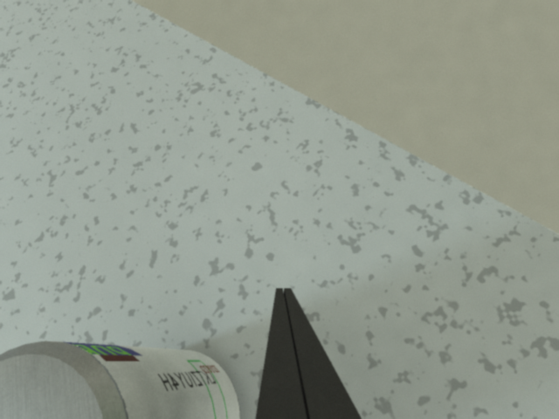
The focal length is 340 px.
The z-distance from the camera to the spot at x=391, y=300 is 0.2 meters.
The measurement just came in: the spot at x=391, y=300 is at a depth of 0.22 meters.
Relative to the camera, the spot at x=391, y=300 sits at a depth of 0.22 meters.
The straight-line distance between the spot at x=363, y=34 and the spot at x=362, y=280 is 1.43 meters.
